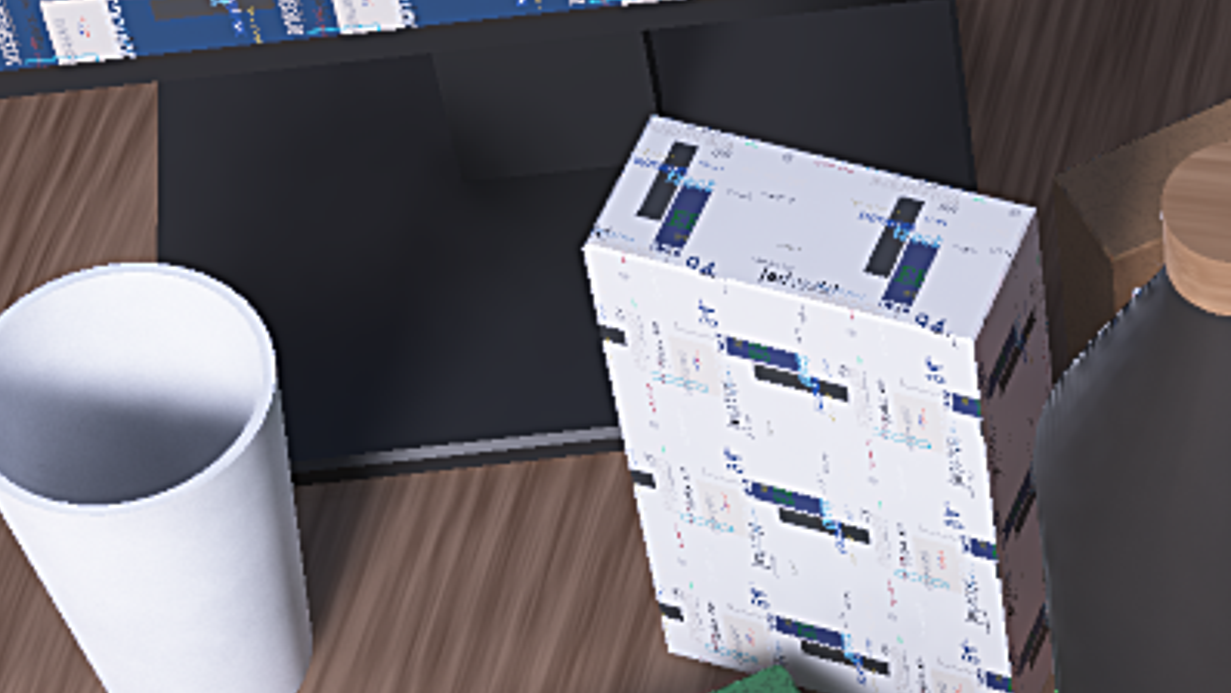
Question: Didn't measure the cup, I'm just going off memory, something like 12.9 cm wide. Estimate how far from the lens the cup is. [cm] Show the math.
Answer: Real size: about 7.0 cm
Opposite edges: (37, 572), (282, 427)
Apparent size = sqrt((282 - 37)^2 + (572 - 427)^2) = 285 px
Focal length: about 4980 px
Distance from the camera = focal length * real size / apparent size = 4980 * 7.0 / 285 = 122.3 cm
